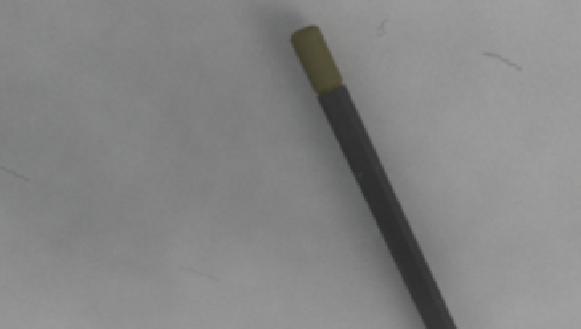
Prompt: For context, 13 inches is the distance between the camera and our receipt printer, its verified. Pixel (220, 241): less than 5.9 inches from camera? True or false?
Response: false

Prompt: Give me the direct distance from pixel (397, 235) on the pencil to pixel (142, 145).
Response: ~2.5 inches

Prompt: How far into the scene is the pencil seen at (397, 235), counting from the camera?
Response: ~6.4 inches

